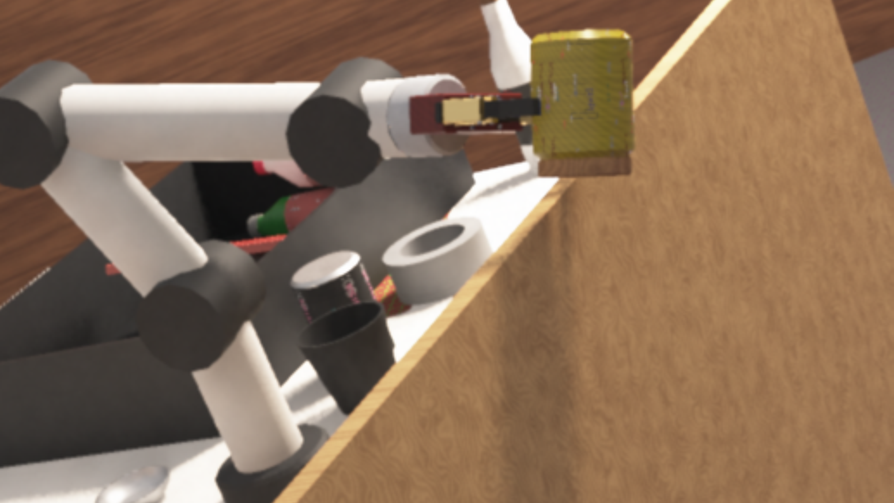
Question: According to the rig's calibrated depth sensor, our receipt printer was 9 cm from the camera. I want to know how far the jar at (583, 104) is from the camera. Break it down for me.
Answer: Actual span ≈ 11.0 cm
Edge pixels: (579, 32), (585, 177)
Span in pixels = √((585 - 579)² + (177 - 32)²) = 145 px
Focal length ≈ 2010 px
Depth = focal length · actual span / span in pixels = 2010 · 11.0 / 145 = 152.5 cm
